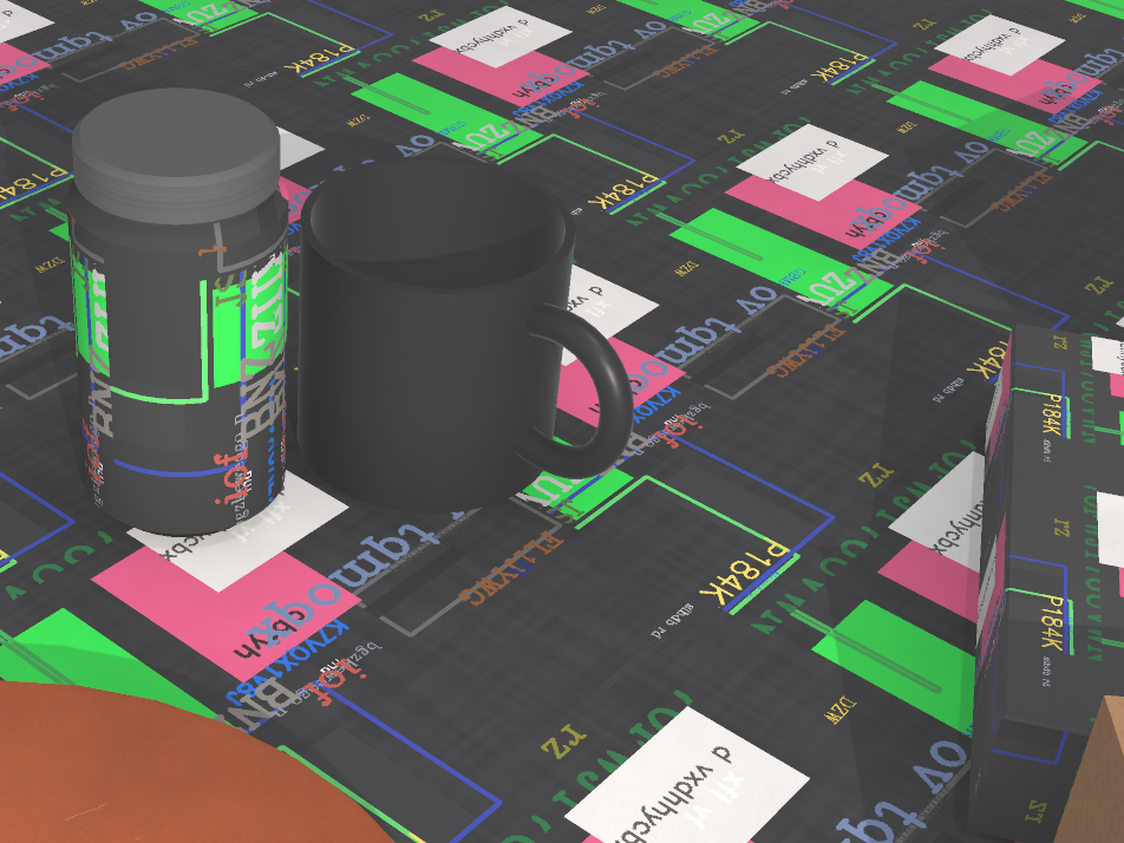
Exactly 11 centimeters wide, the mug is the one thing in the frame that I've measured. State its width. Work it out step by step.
True size ≈ 11.0 cm, as given
There's nothing to calculate: the width is 11.0 cm.
